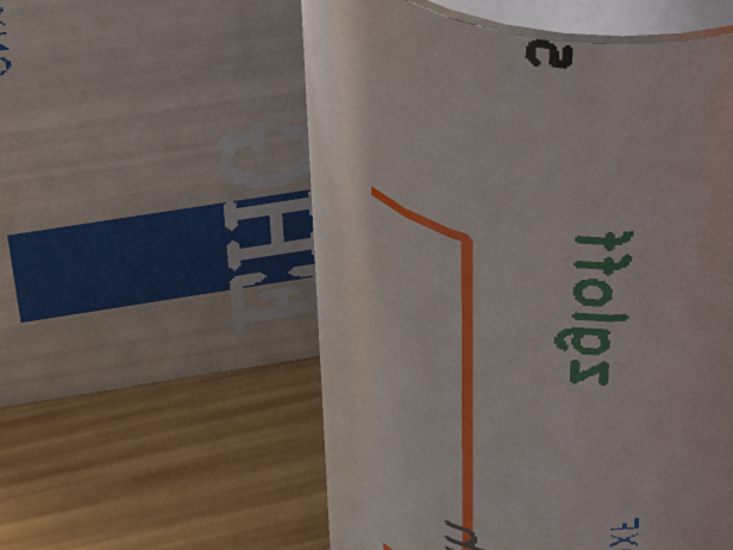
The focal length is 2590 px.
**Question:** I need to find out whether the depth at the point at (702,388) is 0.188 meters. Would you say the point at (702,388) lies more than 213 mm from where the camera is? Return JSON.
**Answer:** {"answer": true}

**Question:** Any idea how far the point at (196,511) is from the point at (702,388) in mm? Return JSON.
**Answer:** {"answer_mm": 107}

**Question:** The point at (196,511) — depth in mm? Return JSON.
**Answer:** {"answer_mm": 363}

